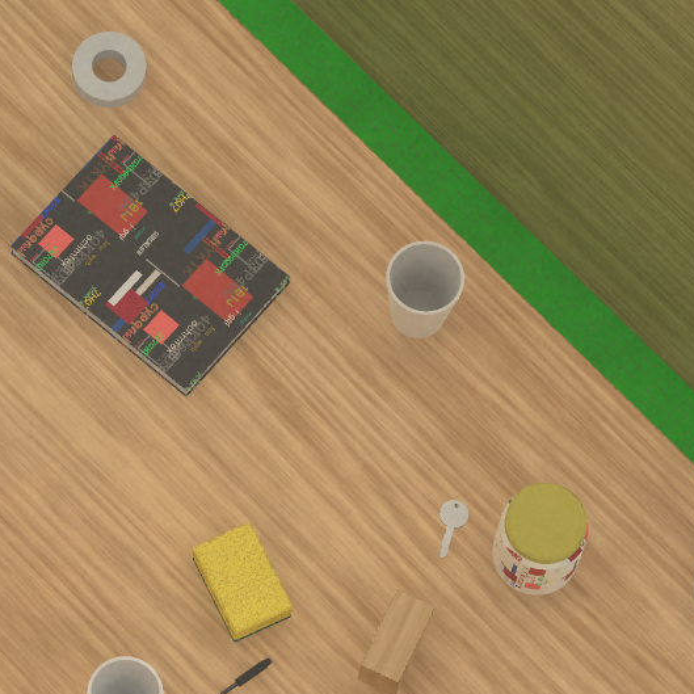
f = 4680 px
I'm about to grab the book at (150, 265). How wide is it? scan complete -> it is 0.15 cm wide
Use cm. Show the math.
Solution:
0.15 cm can't be right, so I'll go by the picture.
Distance ≈ 420.4 cm
Opposite edges: (99, 326), (200, 203)
Span in pixels = √((200 − 99)² + (326 − 203)²) = 159 px
Actual span = distance × span in pixels ÷ focal length = 420.4 × 159 ÷ 4680 = 14.3 cm
